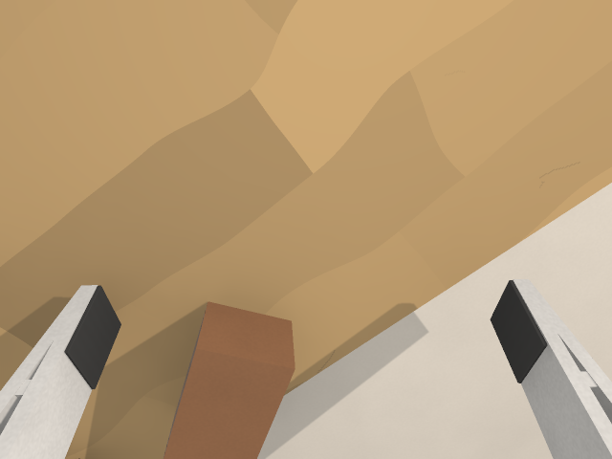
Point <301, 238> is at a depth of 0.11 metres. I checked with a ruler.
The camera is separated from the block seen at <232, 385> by 0.1 metres.
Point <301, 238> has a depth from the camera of 0.11 metres.
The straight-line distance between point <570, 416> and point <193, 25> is 0.11 metres.
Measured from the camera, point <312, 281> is 0.12 metres away.
